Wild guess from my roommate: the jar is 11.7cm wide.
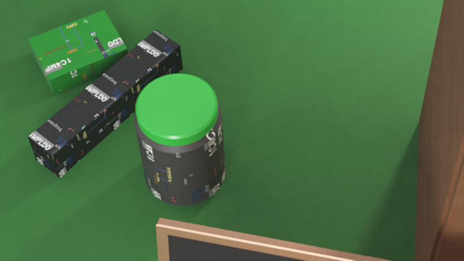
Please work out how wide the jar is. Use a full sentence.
The physical width of the jar comes out to 7.9cm.
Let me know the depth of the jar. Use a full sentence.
The camera sees the jar at a depth of 85cm.
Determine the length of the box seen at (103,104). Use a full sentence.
The true length of the box seen at (103,104), not its pixel size, is 18.9cm.
